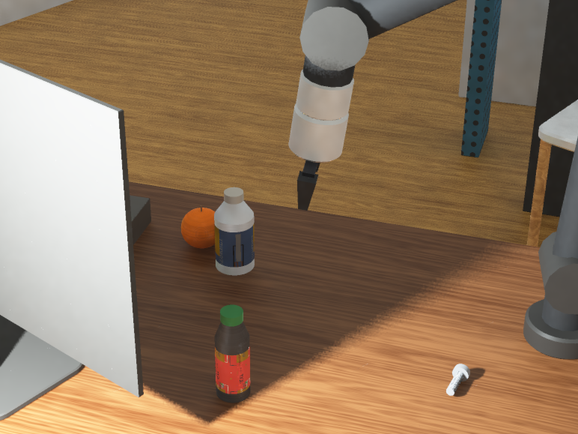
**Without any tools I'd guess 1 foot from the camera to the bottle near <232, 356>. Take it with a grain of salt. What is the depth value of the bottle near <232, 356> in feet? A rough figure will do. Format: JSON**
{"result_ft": 5}

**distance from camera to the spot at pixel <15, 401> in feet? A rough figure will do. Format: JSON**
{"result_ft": 5}

